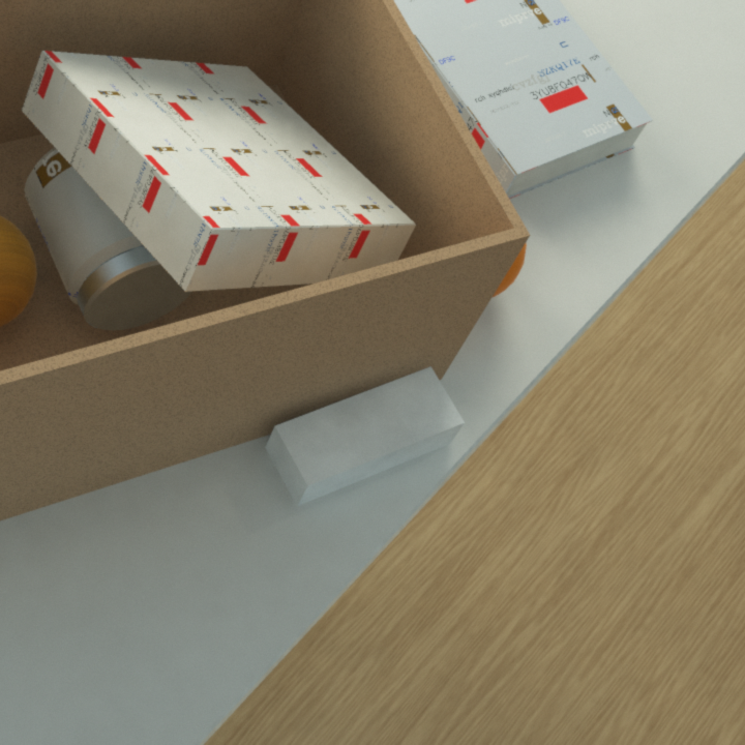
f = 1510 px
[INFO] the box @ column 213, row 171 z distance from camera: 83.7 cm
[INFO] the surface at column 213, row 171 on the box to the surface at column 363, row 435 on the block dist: 19.1 cm
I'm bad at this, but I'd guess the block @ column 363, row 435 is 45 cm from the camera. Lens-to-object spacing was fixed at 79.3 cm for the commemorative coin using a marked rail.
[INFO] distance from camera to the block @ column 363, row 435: 92.1 cm
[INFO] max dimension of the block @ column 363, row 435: 11.8 cm
